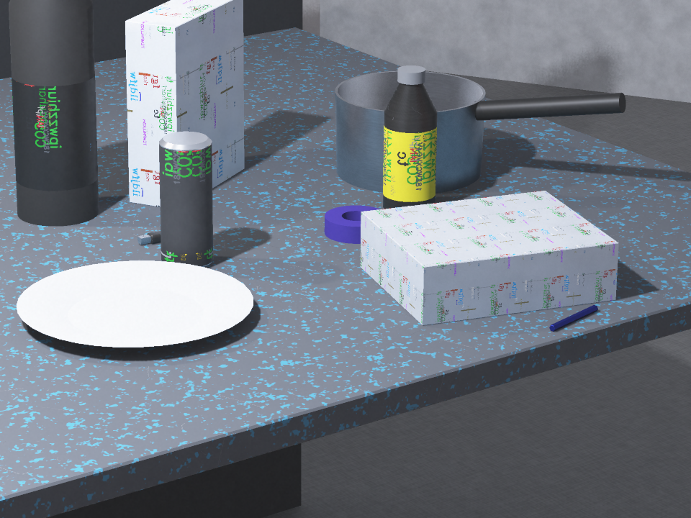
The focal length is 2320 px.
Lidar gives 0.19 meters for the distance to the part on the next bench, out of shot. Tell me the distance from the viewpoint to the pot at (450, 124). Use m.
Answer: 2.55 m, roughly.
